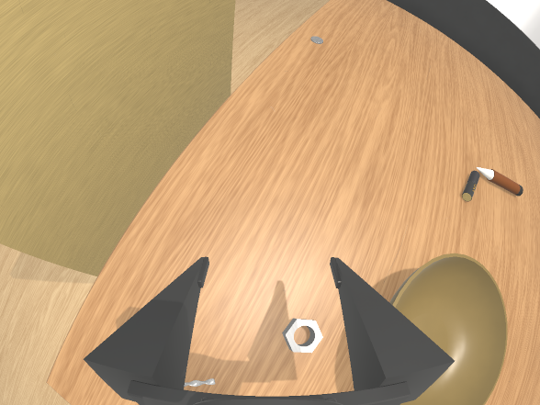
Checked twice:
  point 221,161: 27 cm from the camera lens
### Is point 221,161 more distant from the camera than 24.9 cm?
Yes

